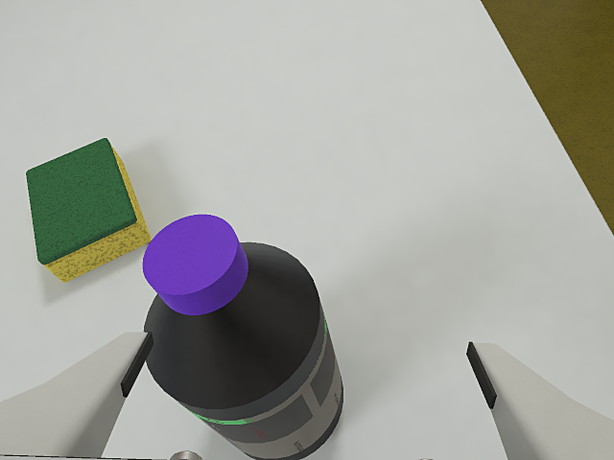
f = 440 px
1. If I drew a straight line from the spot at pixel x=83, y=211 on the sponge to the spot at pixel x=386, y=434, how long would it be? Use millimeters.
251 millimetres
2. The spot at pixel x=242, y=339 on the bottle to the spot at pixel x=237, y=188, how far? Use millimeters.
223 millimetres
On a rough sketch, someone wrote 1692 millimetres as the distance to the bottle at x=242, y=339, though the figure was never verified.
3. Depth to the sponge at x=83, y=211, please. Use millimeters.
321 millimetres
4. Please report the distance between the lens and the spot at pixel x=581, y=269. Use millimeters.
267 millimetres
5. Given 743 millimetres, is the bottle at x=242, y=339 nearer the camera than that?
Yes
